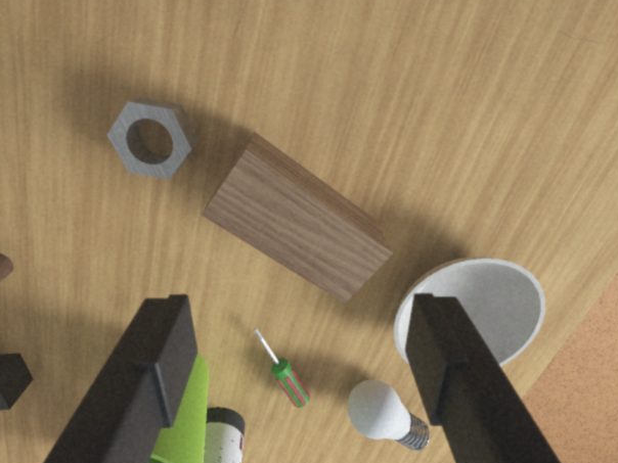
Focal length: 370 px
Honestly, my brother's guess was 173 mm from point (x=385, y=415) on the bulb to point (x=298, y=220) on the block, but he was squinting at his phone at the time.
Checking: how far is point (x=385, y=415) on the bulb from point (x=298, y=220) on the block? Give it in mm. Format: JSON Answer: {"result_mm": 177}
